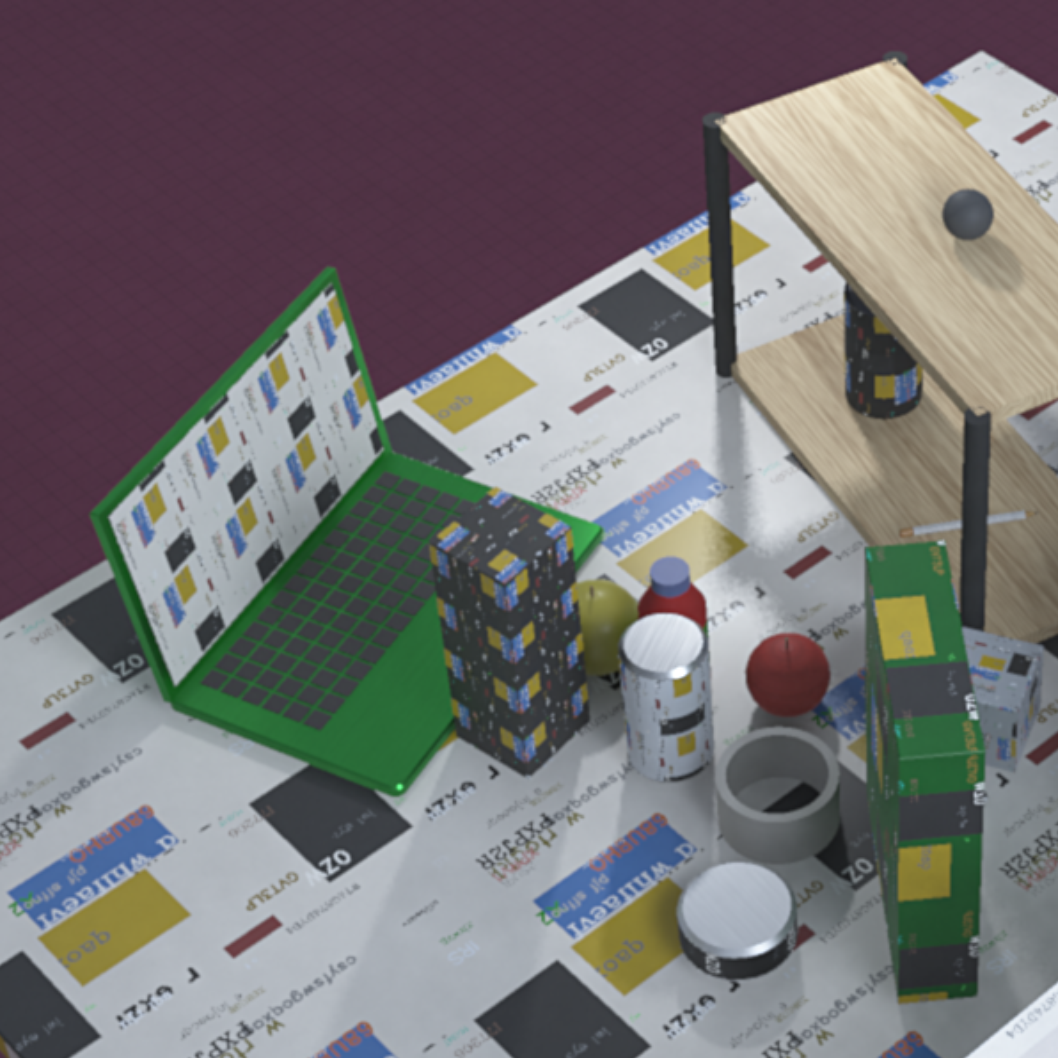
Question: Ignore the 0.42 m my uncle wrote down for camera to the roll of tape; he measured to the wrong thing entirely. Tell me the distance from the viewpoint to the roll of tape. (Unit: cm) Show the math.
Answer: Actual size ≈ 8.8 cm
Edge pixels: (718, 796), (838, 796)
Size in pixels = 838 - 718 = 120 px
Focal length ≈ 3020 px
Depth = focal length · actual size / size in pixels = 3020 · 8.8 / 120 = 221.5 cm
